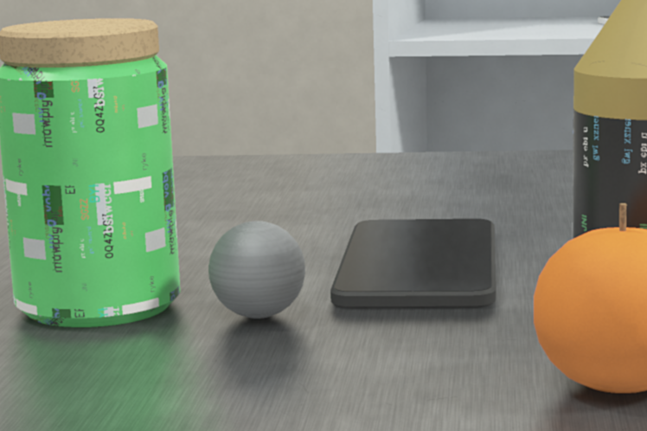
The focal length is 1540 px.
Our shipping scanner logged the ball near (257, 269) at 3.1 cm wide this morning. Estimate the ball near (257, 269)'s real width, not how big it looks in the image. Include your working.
Real size ≈ 3.1 cm (given)
So the width is 3.1 cm.
